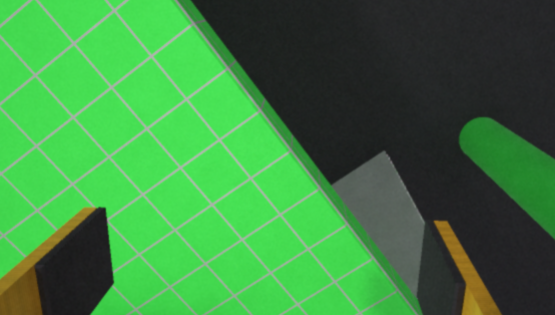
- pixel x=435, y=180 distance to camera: 0.953 metres.
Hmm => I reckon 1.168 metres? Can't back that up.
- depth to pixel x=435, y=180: 0.953 metres.
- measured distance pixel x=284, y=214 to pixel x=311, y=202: 0.016 metres.
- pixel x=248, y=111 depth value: 0.225 metres.
